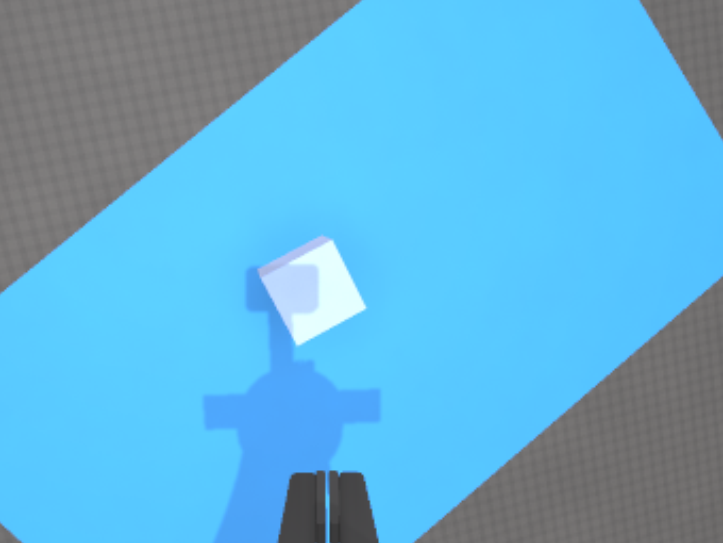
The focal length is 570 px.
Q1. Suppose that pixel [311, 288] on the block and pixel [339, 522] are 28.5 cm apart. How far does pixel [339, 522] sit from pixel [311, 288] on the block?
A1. 28.5 cm

